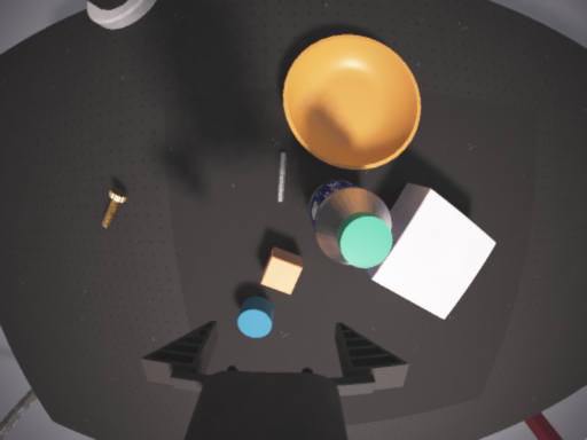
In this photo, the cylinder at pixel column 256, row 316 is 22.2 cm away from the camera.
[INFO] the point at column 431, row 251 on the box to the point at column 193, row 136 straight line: 20.3 cm
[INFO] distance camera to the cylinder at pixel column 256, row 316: 22.2 cm
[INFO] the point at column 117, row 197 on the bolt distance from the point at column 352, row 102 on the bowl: 20.6 cm
